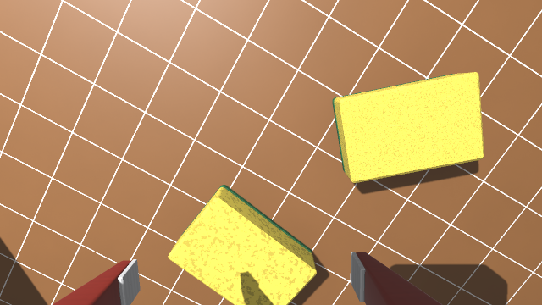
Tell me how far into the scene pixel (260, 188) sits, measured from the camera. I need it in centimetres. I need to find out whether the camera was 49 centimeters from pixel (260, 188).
The depth of pixel (260, 188) is 24.5 centimeters.
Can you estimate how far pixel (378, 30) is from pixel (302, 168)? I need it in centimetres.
As the crow flies, pixel (302, 168) to pixel (378, 30) is 11.3 centimeters.
